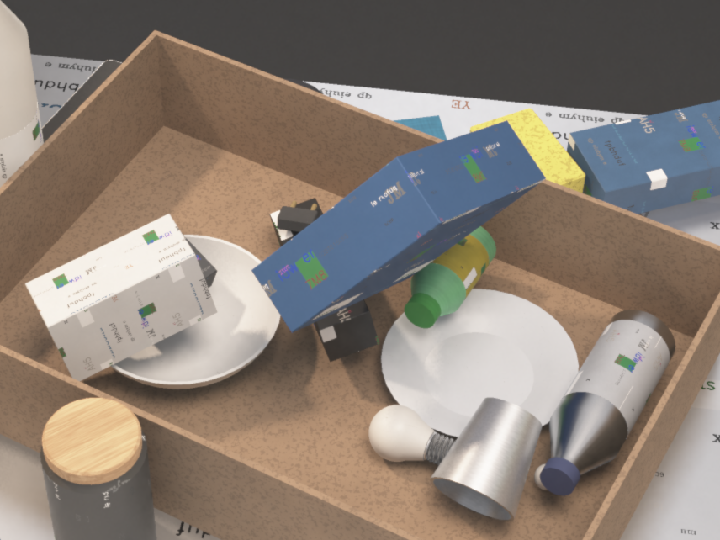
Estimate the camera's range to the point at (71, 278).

4.9ft

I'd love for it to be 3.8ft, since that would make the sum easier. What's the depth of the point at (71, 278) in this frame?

4.9ft

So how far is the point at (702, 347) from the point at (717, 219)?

0.9ft

